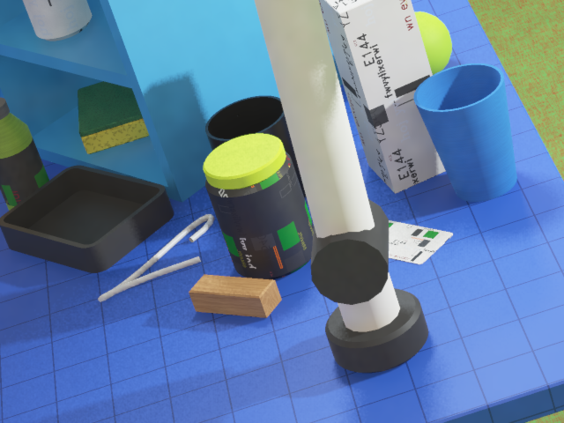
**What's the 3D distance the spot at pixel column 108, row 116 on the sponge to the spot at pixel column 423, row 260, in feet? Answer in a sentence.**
The 3D distance between the spot at pixel column 108, row 116 on the sponge and the spot at pixel column 423, row 260 comes to 1.7ft.

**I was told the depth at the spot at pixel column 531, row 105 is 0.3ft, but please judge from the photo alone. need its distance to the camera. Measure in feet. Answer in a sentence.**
The spot at pixel column 531, row 105 is at a depth of 11.9ft.

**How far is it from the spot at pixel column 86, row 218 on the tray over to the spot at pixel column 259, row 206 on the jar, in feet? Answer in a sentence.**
As the crow flies, the spot at pixel column 86, row 218 on the tray to the spot at pixel column 259, row 206 on the jar is 1ft.

